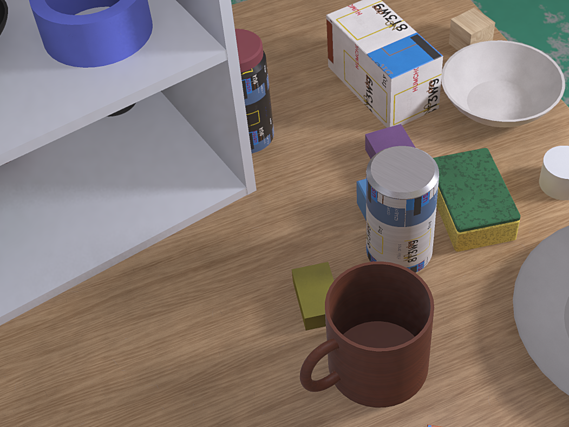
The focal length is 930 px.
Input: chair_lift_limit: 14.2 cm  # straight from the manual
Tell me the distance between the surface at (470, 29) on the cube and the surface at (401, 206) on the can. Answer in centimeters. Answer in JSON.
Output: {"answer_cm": 35.8}
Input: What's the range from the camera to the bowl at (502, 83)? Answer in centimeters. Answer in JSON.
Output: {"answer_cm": 107.5}
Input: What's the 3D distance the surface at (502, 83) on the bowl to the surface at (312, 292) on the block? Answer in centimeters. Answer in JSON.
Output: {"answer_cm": 37.8}
